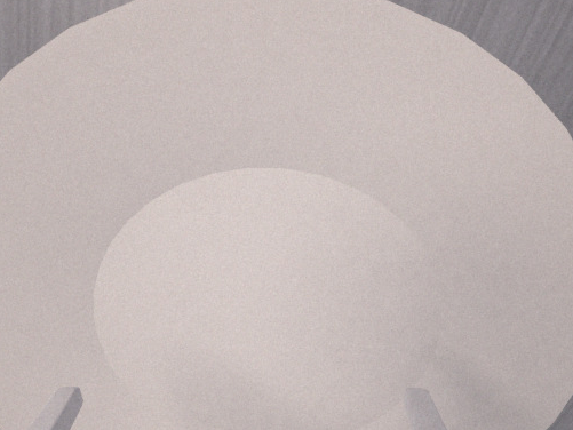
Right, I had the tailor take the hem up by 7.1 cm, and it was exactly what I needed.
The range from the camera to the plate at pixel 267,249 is 12 cm.
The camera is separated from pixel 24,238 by 11 cm.
